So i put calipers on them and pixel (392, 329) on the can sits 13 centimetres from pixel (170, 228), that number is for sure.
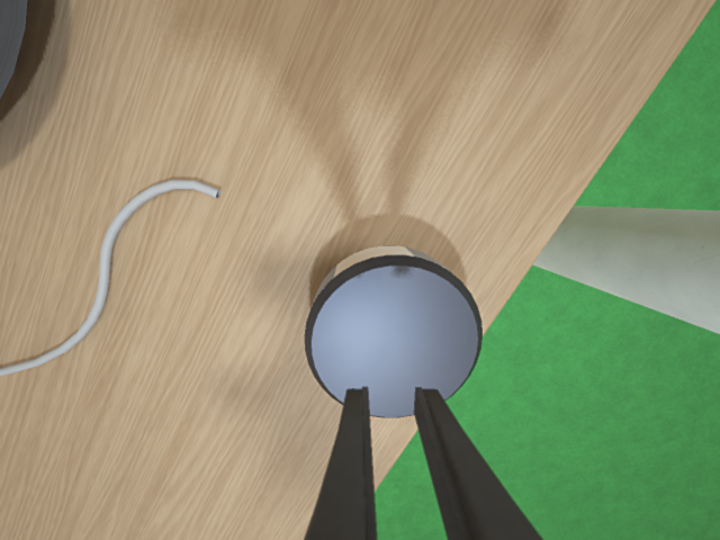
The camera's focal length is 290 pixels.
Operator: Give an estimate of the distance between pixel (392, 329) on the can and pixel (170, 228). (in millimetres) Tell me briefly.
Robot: Using the given value, 130 millimeters.
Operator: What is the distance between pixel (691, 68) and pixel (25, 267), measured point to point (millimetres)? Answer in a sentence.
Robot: I get 1403 millimeters.
